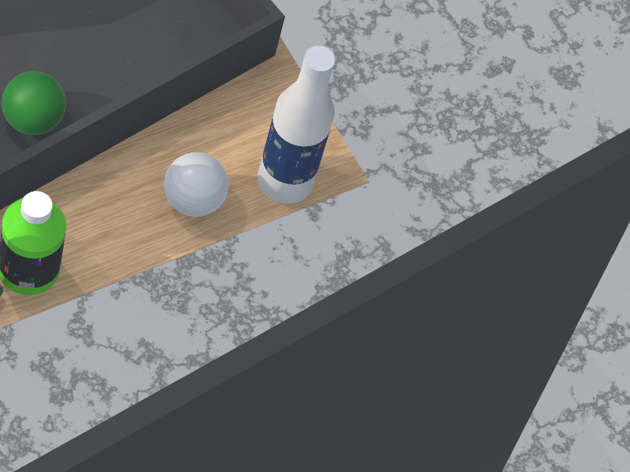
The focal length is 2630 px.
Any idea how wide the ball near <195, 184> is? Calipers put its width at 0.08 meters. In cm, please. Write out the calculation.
True size = 8.0 cm, as given
There's nothing to calculate: the width is 8.0 cm.
